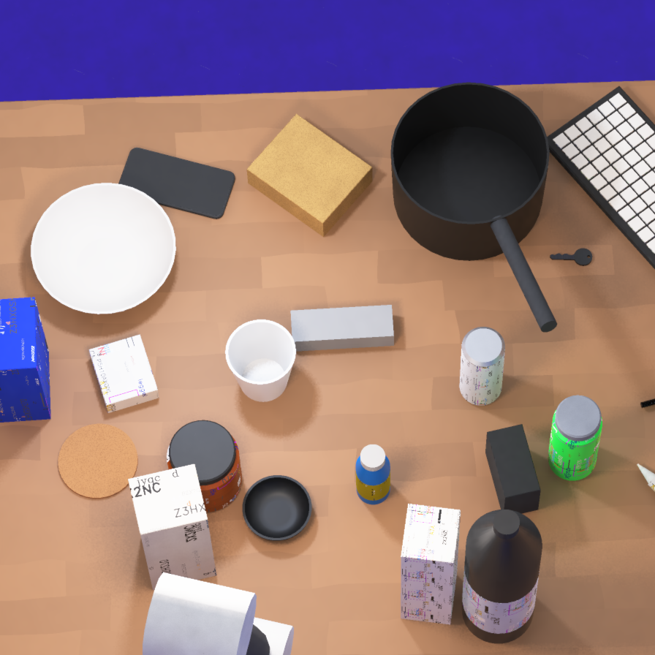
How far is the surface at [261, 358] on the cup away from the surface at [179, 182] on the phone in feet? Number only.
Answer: 0.9
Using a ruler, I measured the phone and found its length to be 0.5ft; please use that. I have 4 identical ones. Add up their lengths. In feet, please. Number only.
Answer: 2
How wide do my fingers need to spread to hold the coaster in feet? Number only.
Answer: 0.3
